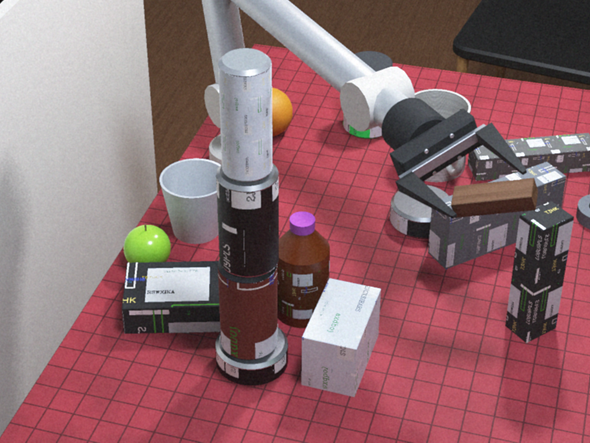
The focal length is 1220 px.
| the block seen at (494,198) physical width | 0.03 metres |
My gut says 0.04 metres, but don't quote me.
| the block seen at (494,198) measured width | 0.03 metres |
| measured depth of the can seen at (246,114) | 1.22 metres |
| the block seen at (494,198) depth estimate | 1.26 metres |
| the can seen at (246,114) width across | 0.05 metres |
